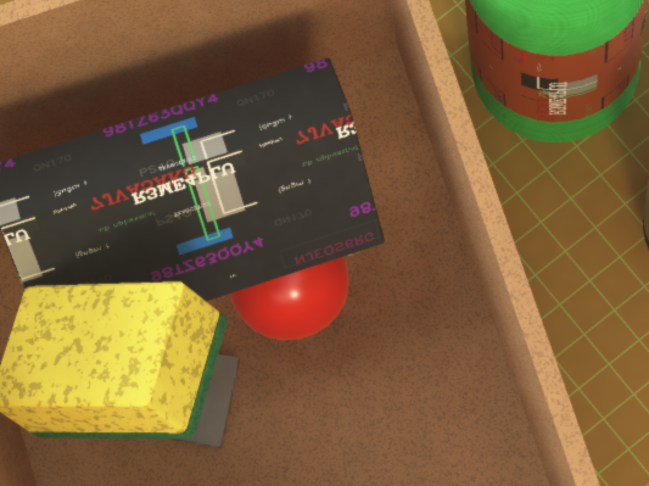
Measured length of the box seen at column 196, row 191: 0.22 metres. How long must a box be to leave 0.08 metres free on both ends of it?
0.38 metres

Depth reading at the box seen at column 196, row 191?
about 1.71 metres

